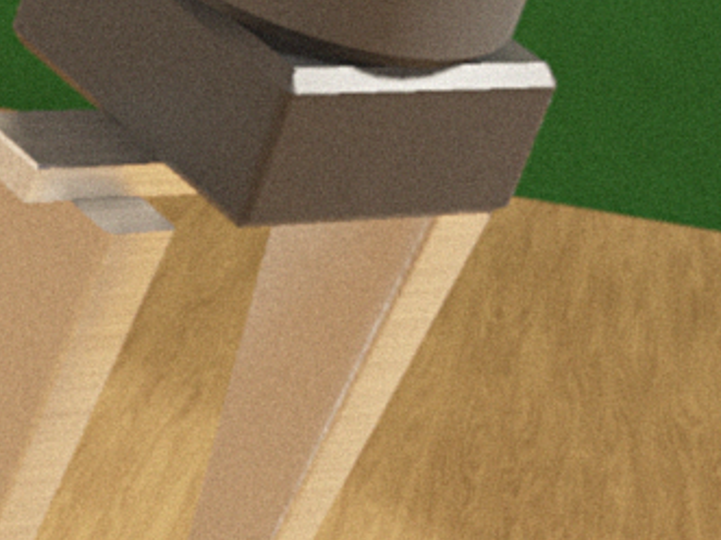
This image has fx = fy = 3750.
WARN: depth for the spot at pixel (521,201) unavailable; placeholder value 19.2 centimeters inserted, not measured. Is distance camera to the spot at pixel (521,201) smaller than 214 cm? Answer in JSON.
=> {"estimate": false}
